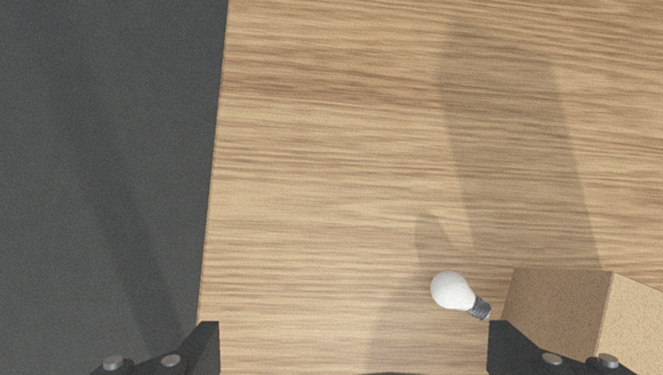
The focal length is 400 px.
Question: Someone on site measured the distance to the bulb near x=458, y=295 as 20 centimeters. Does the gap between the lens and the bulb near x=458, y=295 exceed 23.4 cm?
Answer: No

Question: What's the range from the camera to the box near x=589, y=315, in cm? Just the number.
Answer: 16.1

